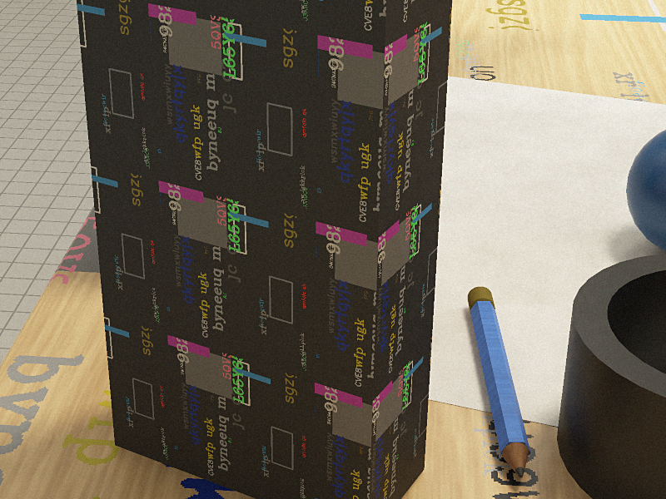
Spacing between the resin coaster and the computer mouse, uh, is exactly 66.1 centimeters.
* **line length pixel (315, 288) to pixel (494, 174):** 28 centimeters
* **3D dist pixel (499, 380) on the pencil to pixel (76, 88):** 272.1 centimeters
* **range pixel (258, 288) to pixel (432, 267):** 5.1 centimeters
